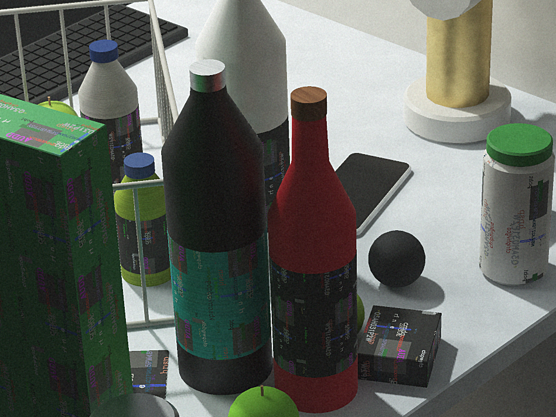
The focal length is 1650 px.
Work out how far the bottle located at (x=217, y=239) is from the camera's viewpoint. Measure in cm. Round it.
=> About 142 centimeters.
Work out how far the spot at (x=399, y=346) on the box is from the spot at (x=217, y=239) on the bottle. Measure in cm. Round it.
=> About 21 centimeters.
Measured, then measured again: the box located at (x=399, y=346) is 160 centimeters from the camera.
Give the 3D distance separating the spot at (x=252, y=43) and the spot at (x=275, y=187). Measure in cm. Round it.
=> About 17 centimeters.
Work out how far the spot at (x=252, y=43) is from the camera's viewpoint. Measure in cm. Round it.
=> About 166 centimeters.
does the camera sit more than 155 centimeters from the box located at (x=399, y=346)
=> Yes.
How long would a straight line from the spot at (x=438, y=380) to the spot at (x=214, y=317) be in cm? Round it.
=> About 23 centimeters.
